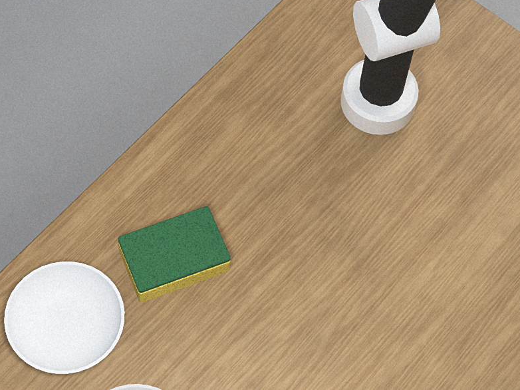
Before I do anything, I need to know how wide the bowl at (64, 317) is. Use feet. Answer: Maybe 0.4 feet.
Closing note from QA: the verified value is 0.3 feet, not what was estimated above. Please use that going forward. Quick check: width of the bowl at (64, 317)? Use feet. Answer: 0.3 feet wide.
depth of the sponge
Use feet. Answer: 3.8 feet.
